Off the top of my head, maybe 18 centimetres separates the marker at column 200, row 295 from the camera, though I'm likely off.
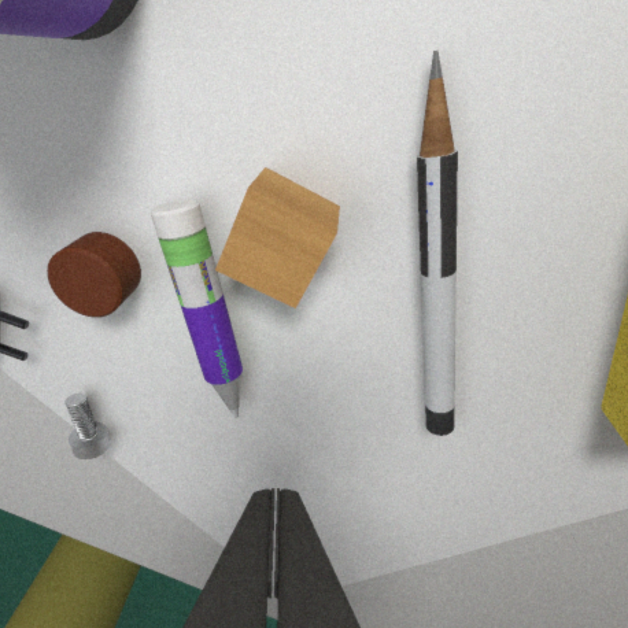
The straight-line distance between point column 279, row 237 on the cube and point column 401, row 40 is 6.9 centimetres.
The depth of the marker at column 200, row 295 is 16.3 centimetres.
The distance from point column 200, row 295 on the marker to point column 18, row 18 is 9.1 centimetres.
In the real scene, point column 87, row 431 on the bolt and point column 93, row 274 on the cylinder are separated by 9.7 centimetres, point to point.
